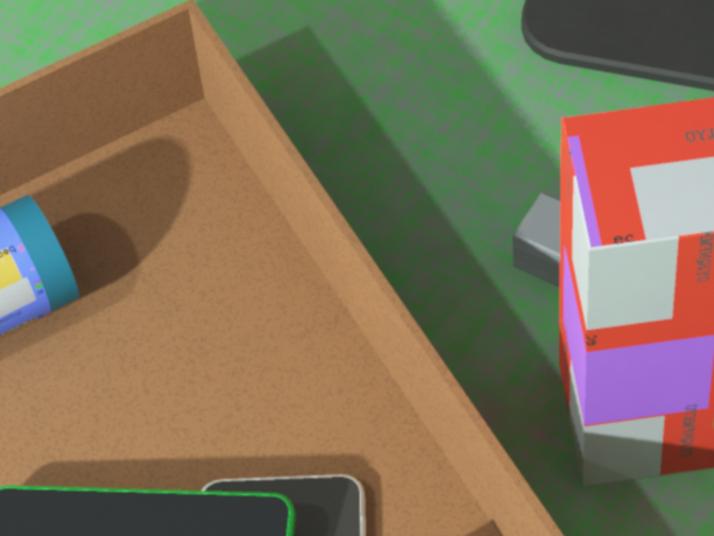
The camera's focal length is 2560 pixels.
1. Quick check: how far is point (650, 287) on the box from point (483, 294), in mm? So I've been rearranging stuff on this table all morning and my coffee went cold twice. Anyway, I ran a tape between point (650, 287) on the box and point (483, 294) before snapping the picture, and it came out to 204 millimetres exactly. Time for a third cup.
Measured point to point, point (650, 287) on the box and point (483, 294) are 204 millimetres apart.
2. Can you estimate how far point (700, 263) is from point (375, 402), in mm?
Measured in 3D, the distance from point (375, 402) to point (700, 263) is 225 millimetres.
